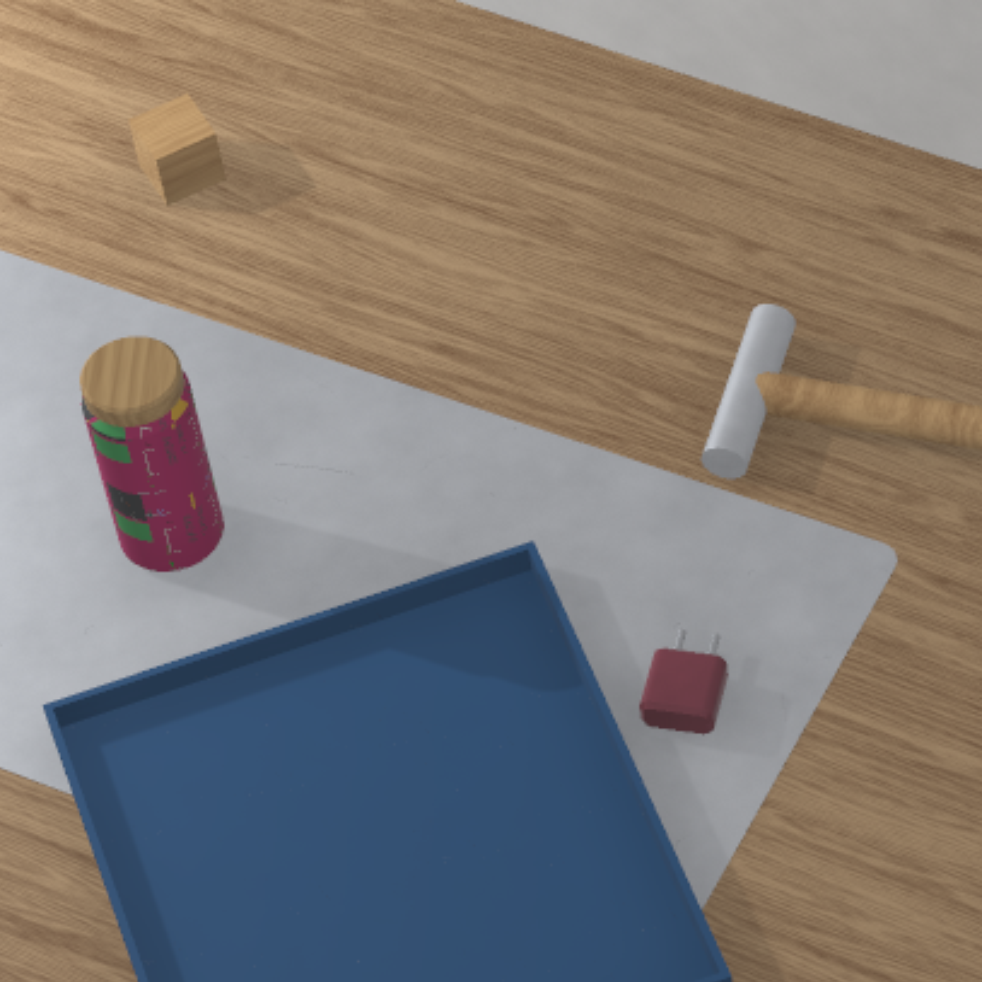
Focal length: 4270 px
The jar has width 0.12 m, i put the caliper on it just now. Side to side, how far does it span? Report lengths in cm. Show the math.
Real span ~ 12.0 cm (given)
Answer: 12.0 cm
